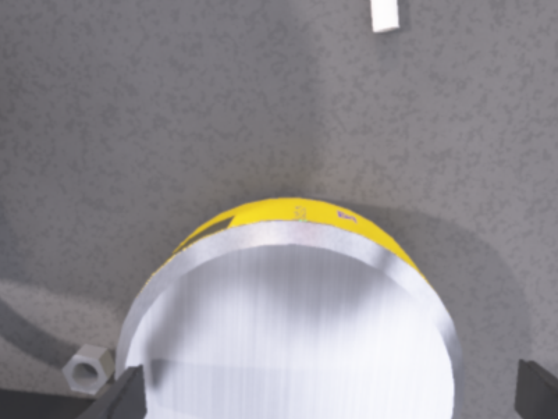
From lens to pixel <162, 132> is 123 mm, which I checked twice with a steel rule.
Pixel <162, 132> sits 123 mm from the camera.
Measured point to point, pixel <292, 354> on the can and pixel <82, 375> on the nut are 81 mm apart.
